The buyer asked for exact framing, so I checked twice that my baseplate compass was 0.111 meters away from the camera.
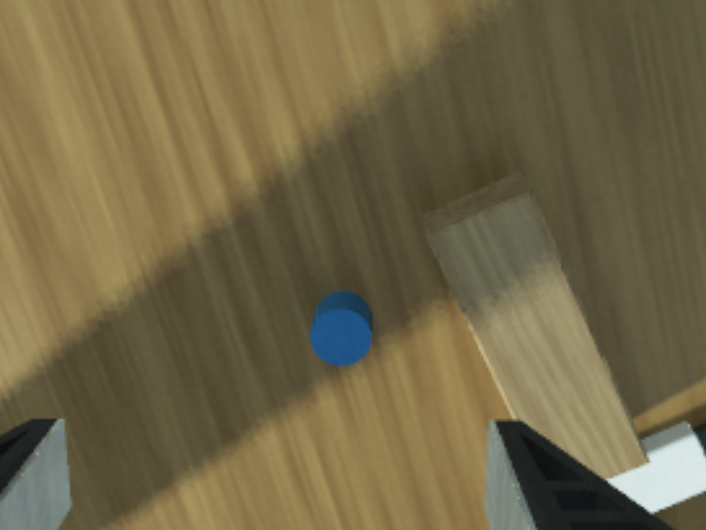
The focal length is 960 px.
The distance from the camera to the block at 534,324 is 0.271 meters.
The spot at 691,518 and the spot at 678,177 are 0.116 meters apart.
